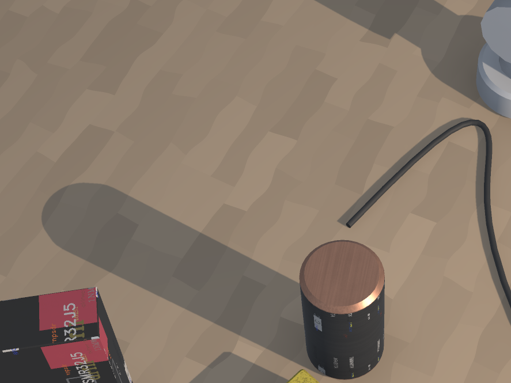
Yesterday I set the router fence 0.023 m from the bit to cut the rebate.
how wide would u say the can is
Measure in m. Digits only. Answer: 0.064
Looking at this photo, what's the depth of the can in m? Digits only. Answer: 0.921
